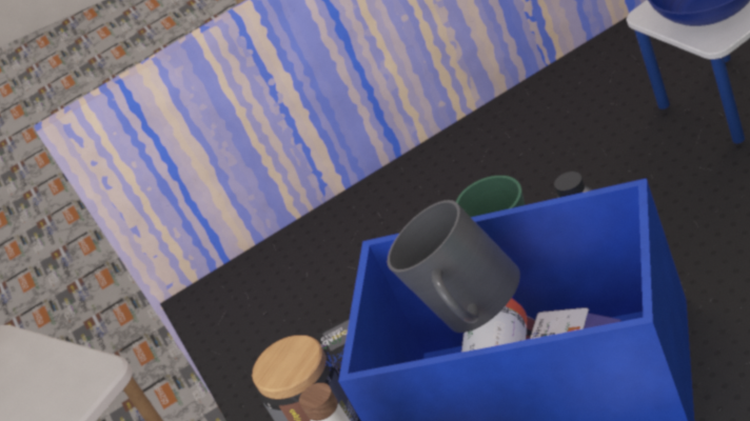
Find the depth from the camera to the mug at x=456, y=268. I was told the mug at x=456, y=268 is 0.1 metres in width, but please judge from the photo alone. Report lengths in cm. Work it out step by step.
Real span ≈ 8.8 cm
Edges: (422, 299), (487, 234)
Span in the image = √((487 - 422)² + (299 - 234)²) = 92 px
Focal length ≈ 1430 px
Distance = focal length × real span / span in the image = 1430 × 8.8 / 92 = 136.8 cm
